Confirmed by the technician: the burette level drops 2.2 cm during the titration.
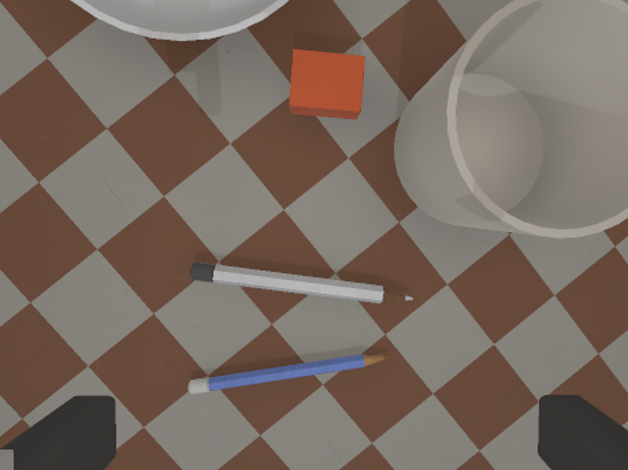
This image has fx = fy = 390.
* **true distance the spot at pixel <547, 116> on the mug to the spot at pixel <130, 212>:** 21.9 cm.
